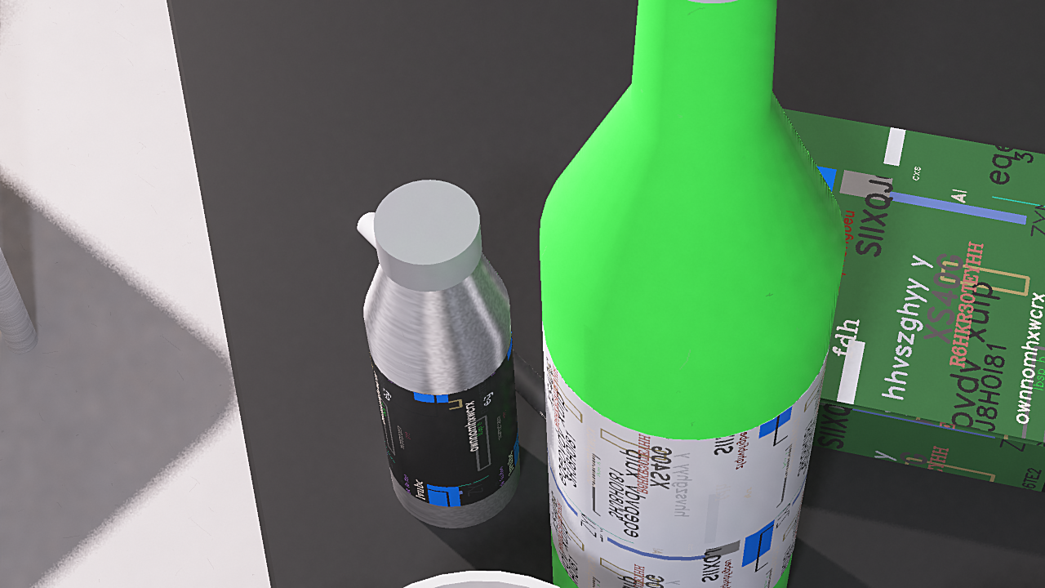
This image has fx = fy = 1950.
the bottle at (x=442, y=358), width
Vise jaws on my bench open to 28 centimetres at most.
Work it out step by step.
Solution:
Depth ≈ 58.4 cm
Opposite edges: (370, 359), (512, 348)
Size in pixels = √((512 − 370)² + (359 − 348)²) = 142 px
Actual size = depth × size in pixels / focal length = 58.4 × 142 / 1950 = 4.3 cm
